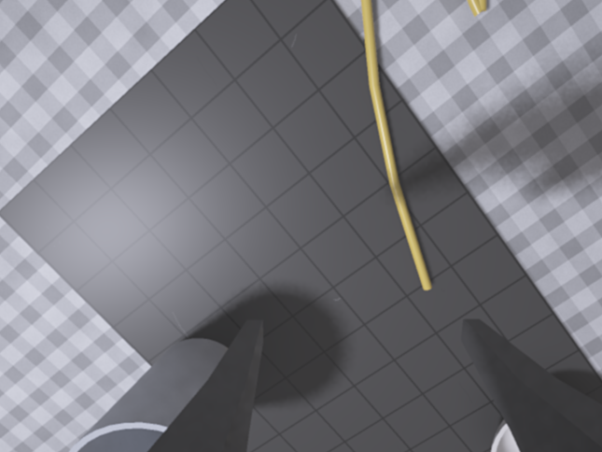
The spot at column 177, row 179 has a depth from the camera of 9.7 inches.
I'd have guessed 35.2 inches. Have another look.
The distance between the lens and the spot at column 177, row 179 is 9.7 inches.
